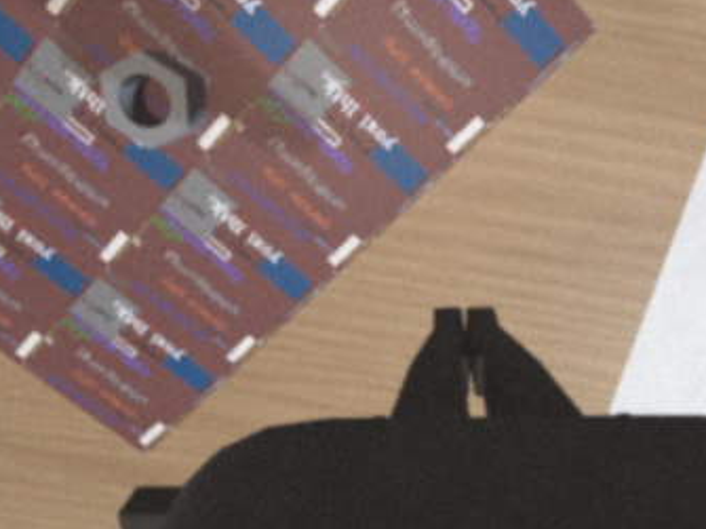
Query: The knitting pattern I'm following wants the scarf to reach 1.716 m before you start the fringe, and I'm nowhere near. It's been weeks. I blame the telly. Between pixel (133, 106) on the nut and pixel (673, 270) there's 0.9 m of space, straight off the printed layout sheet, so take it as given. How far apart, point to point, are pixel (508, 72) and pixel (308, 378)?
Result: 0.127 m
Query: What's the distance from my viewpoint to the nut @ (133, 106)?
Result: 0.126 m
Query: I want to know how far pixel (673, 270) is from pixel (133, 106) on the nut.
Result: 0.9 m
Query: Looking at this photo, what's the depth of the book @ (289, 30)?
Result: 0.117 m
